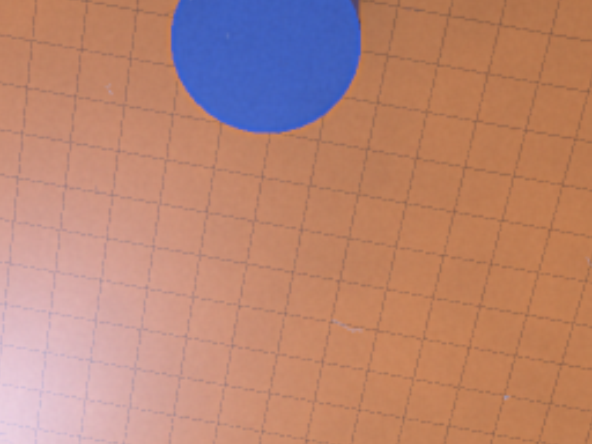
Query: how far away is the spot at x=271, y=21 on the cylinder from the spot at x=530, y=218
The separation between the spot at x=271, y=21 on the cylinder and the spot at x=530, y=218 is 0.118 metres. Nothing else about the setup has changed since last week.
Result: 0.118 metres
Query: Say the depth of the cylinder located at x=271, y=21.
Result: About 0.233 metres
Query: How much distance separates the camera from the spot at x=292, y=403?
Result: About 0.345 metres
